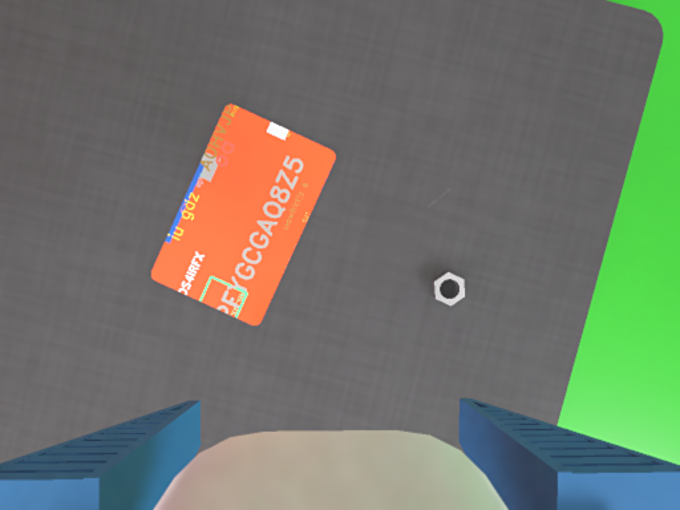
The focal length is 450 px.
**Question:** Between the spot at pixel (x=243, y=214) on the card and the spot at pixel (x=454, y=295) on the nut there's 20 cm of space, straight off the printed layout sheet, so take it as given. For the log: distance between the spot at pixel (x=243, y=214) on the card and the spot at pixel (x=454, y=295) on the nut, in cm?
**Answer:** 20 cm

